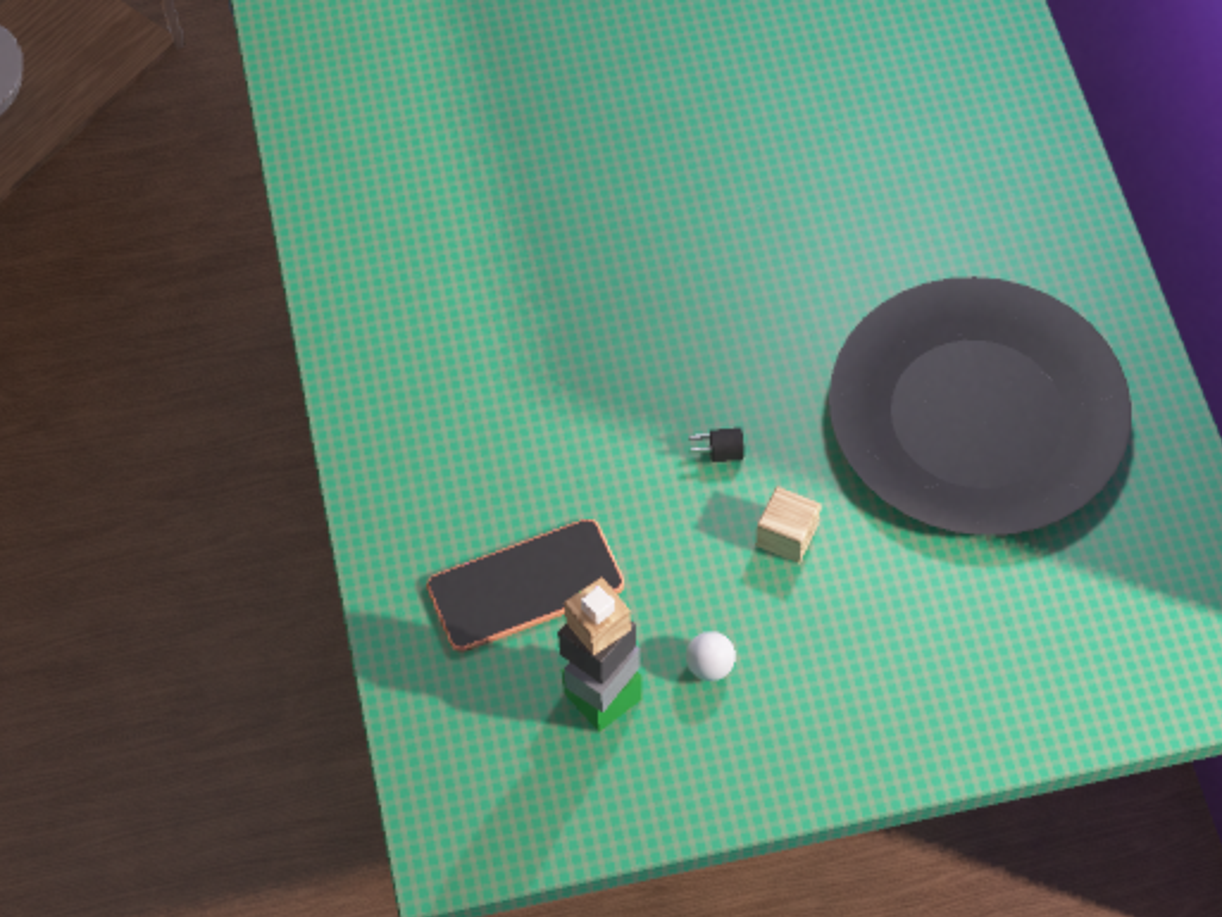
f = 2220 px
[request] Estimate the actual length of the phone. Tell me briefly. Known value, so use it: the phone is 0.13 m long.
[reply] 0.13 m end to end.
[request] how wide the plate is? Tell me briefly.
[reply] 0.22 m wide.
